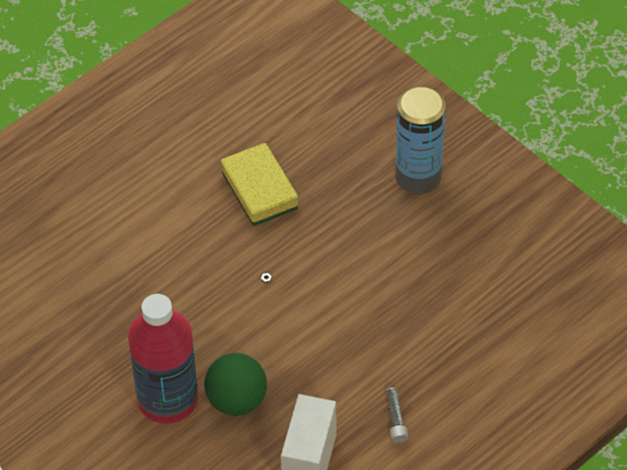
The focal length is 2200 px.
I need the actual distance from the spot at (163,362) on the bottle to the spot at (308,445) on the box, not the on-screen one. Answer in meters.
Roughly 0.17m.
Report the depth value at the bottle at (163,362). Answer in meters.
Roughly 2.24m.
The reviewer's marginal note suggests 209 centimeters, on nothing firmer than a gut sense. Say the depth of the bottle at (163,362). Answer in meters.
Roughly 2.24m.
